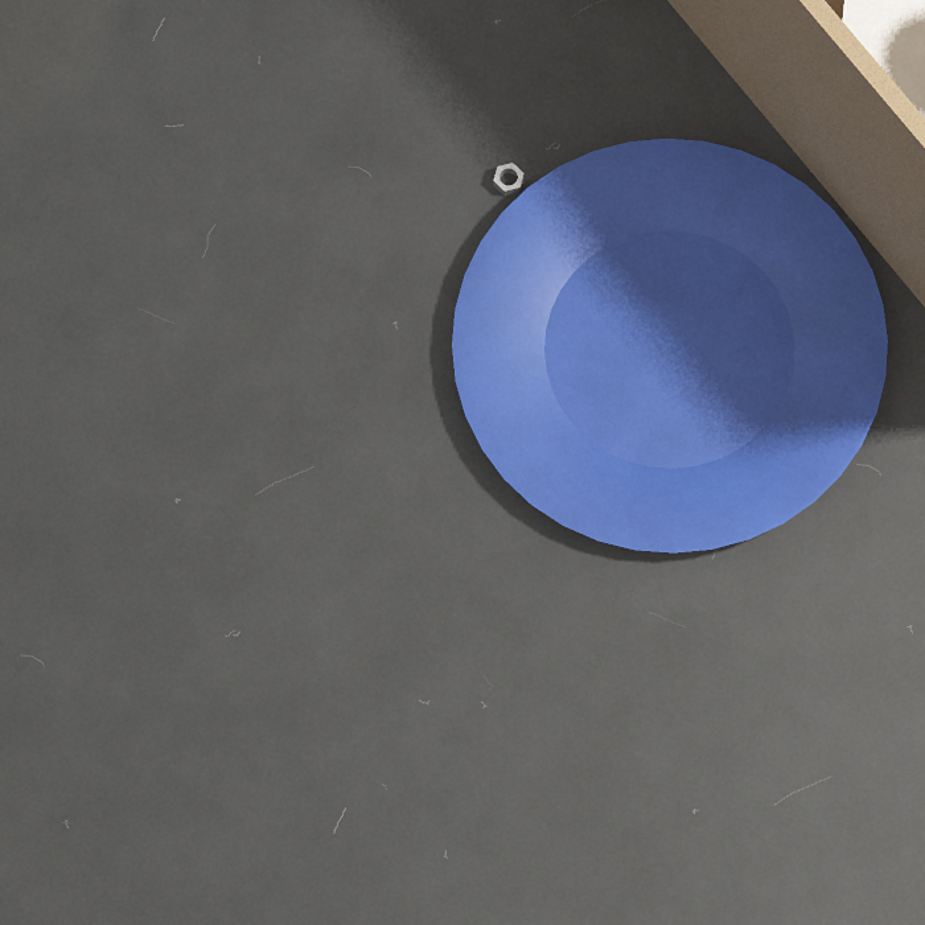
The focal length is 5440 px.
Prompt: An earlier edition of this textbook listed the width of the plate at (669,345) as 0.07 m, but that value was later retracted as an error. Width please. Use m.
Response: 0.25

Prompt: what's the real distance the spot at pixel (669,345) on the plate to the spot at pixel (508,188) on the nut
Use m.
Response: 0.13

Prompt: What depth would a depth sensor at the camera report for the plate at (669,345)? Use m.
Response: 3.16

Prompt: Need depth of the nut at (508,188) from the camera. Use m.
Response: 3.19

